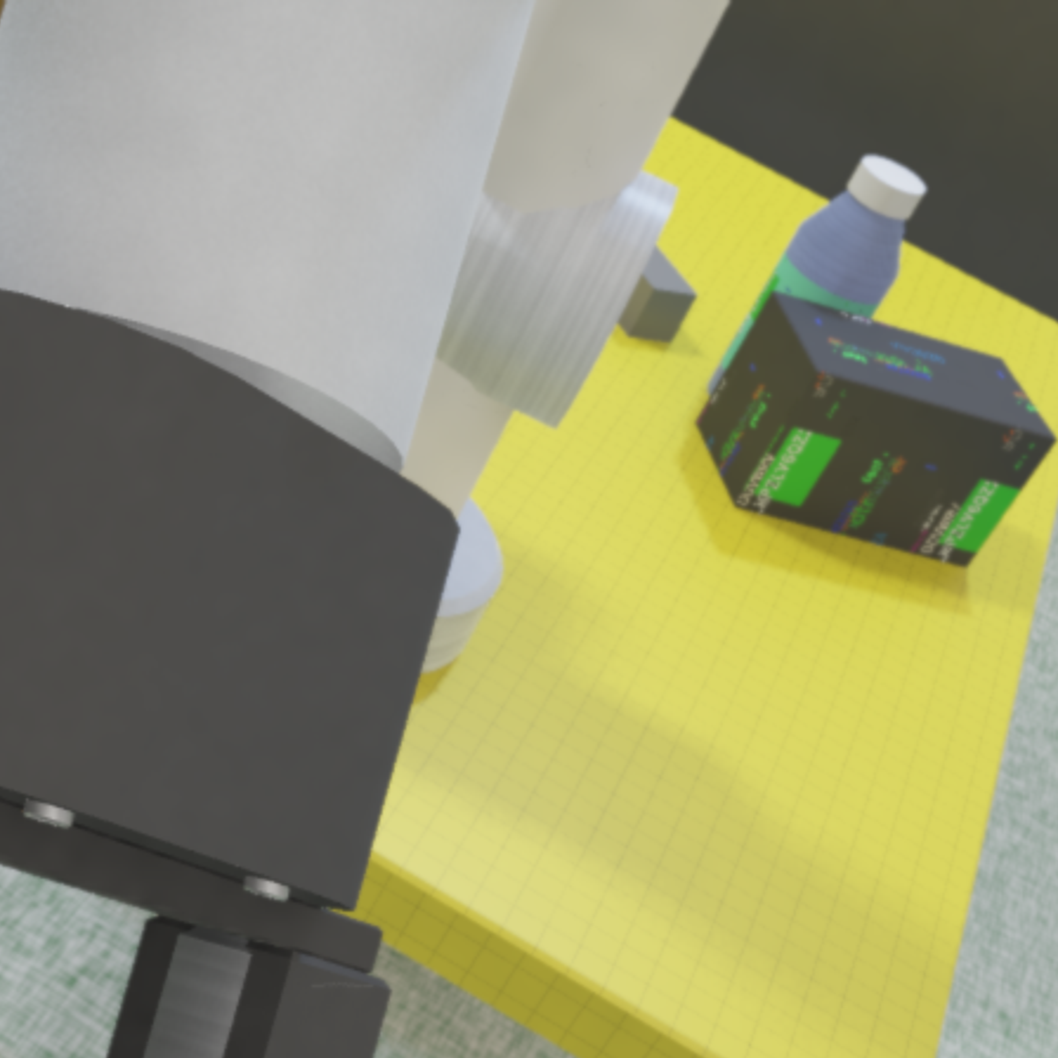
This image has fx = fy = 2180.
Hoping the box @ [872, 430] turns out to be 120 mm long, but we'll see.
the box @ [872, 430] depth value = 930 mm
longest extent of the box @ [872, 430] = 139 mm
